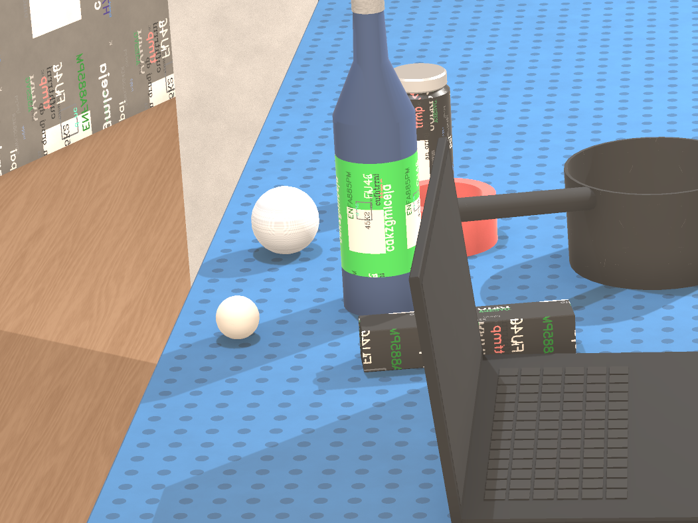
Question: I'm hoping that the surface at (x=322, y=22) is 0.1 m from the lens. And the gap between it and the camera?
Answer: 3.6 m

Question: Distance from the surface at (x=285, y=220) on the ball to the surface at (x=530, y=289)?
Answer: 0.26 m

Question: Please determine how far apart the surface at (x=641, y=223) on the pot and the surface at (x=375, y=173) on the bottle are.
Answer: 0.26 m

